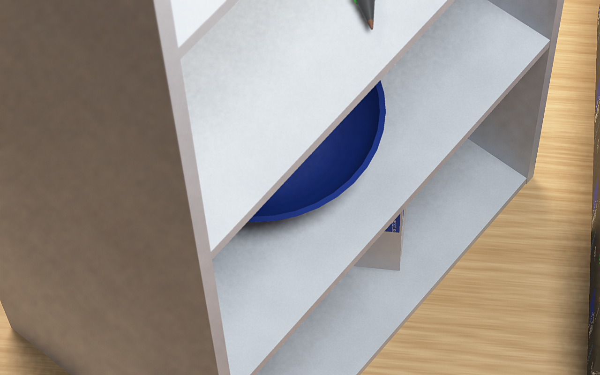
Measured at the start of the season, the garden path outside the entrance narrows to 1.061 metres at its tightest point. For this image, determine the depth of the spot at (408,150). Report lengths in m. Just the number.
0.906
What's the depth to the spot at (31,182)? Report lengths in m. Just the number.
0.789
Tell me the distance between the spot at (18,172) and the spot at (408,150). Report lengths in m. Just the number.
0.213
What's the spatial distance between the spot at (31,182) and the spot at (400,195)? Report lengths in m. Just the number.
0.198
